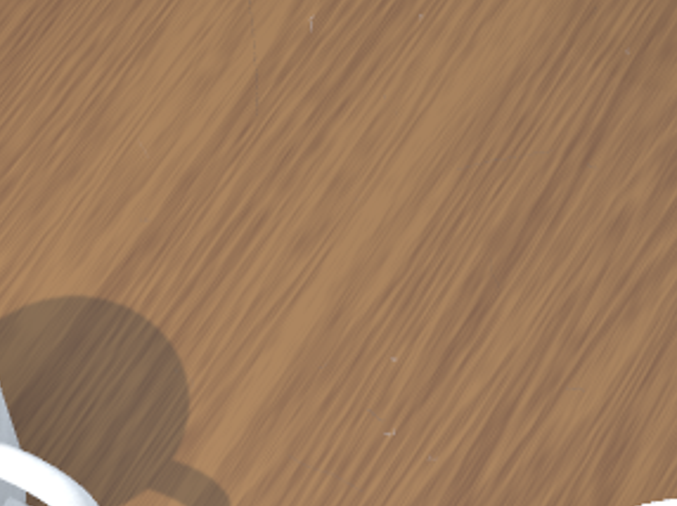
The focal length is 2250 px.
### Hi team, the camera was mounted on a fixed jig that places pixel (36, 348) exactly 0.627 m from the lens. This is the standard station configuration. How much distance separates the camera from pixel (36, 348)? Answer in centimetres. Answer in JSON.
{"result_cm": 62.7}

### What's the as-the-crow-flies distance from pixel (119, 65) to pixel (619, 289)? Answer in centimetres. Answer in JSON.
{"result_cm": 16.2}

